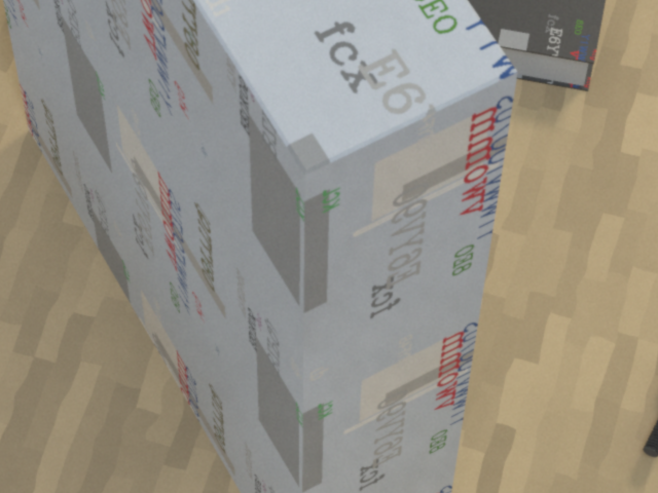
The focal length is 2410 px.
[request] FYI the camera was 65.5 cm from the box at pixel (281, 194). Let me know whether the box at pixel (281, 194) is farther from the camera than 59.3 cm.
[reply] Yes.
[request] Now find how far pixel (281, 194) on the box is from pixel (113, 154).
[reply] As the crow flies, pixel (281, 194) on the box to pixel (113, 154) is 21.1 cm.
